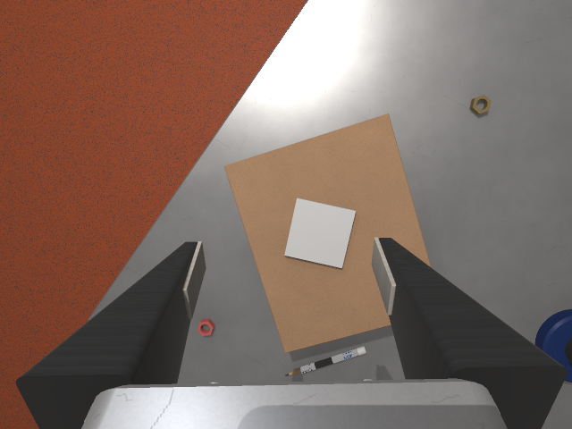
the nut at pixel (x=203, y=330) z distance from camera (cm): 53.6
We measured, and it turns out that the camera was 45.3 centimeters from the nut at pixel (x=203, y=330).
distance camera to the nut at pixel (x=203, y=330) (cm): 45.3
